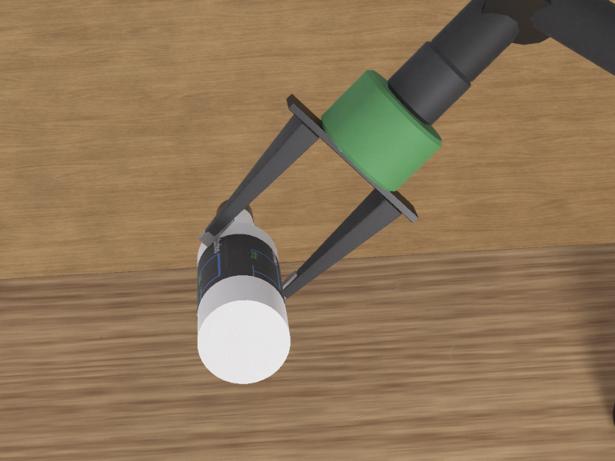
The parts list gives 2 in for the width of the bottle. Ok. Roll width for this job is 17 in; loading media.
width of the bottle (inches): 2
